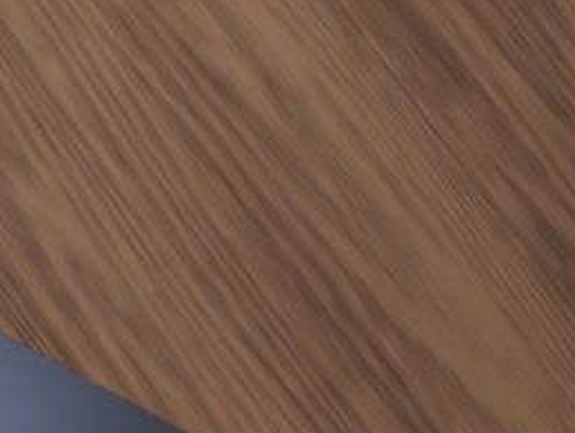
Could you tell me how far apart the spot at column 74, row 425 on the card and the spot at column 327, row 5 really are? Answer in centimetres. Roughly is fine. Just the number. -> 10
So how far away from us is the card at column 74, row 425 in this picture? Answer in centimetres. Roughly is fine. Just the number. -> 22
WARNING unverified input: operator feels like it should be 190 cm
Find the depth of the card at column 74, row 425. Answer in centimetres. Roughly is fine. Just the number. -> 22
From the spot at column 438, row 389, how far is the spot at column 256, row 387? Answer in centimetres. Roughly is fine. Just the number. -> 4
